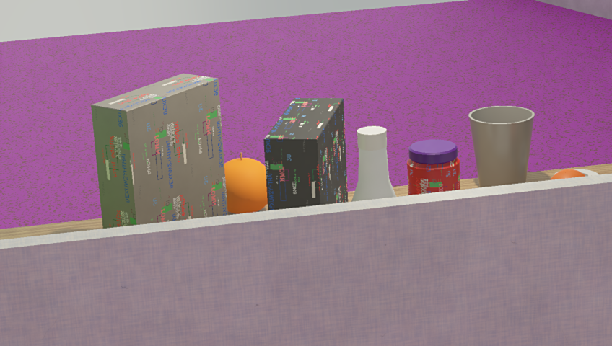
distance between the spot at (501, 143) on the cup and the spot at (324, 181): 0.48 m
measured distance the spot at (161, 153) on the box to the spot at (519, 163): 0.51 m
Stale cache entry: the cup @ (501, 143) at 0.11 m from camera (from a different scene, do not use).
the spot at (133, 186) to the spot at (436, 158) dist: 0.37 m
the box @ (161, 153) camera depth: 1.87 m
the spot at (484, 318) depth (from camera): 1.25 m
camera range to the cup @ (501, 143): 2.07 m
